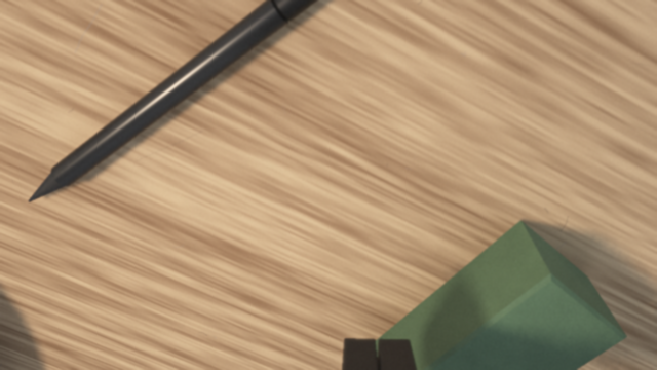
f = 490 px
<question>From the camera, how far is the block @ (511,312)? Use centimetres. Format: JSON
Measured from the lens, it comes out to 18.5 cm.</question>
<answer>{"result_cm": 18.5}</answer>
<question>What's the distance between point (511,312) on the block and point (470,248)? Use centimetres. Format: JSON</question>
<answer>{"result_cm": 4.2}</answer>
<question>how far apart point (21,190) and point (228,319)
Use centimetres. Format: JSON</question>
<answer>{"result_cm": 11.3}</answer>
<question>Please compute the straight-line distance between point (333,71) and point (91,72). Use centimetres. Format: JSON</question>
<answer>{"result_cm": 9.6}</answer>
